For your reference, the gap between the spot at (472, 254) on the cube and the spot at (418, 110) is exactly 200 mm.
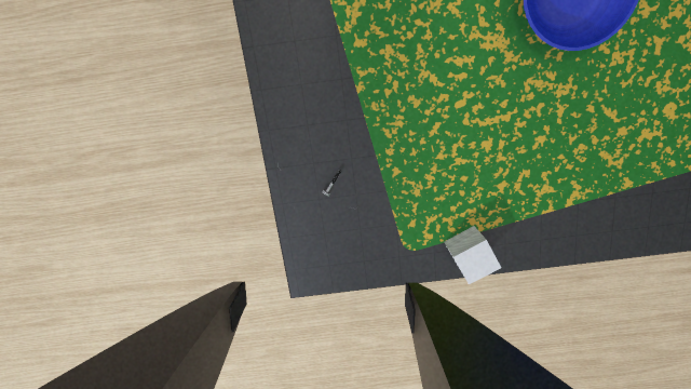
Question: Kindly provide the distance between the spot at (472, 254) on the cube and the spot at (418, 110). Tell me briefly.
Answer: Using the given value, 200 mm.

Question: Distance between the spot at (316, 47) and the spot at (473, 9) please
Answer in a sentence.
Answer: It comes to 192 mm.

